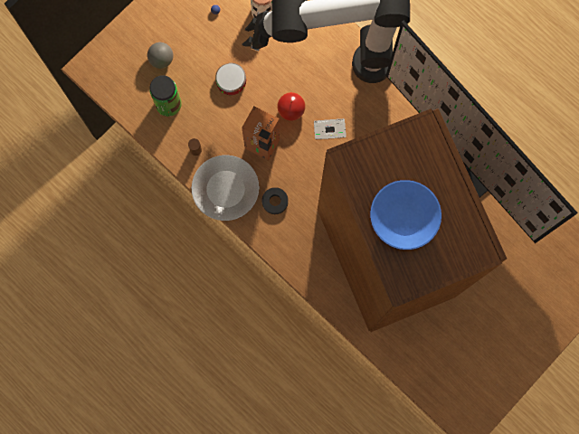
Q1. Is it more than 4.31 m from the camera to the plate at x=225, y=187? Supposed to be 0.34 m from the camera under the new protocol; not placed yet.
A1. no

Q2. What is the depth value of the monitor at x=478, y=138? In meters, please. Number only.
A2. 2.41

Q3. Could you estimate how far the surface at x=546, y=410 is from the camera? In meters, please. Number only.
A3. 3.48

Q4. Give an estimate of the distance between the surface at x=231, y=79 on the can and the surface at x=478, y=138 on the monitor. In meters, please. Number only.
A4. 0.73

